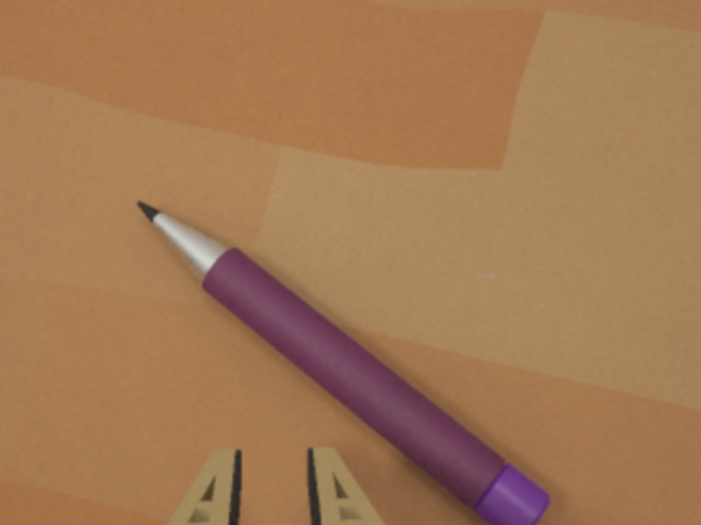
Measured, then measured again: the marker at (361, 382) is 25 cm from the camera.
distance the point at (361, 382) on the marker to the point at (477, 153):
9.1 cm
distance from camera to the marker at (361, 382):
25 cm
